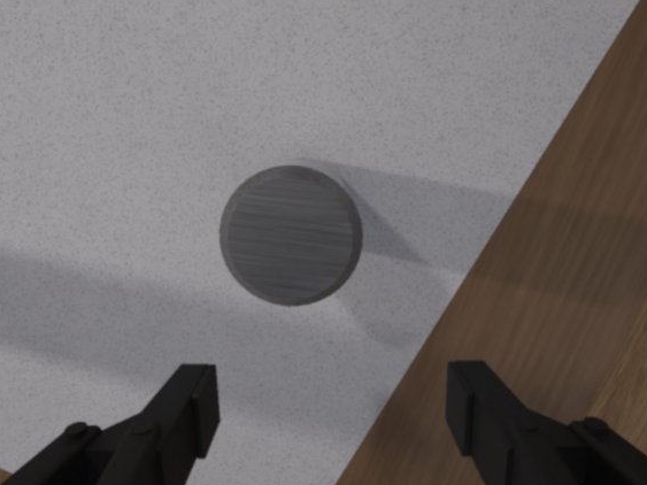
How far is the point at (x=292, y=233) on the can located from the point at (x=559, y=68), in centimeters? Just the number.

22.1

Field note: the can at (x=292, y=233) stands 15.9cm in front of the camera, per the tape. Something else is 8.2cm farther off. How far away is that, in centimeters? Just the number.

24.1

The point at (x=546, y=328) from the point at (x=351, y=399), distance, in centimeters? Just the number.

15.8

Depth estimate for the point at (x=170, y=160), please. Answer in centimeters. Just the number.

29.2

